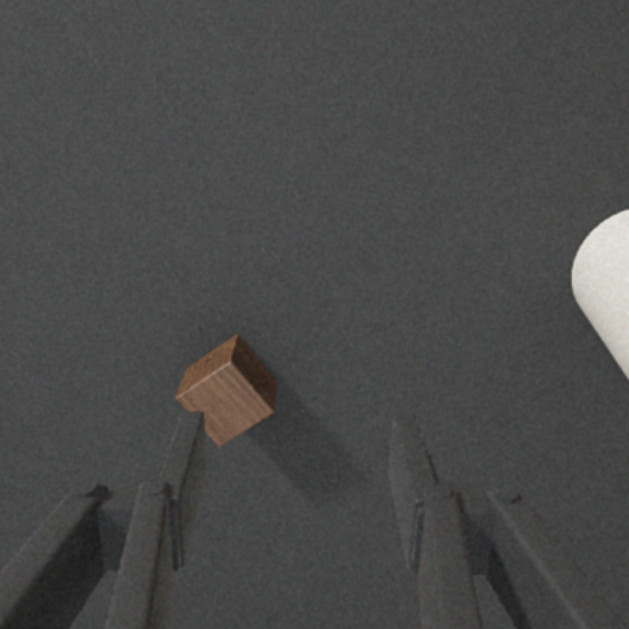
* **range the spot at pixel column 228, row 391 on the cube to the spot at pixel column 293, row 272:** 6 cm
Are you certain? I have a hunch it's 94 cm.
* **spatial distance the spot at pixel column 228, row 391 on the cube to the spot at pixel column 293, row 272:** 6 cm
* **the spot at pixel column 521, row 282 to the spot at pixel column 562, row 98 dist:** 8 cm
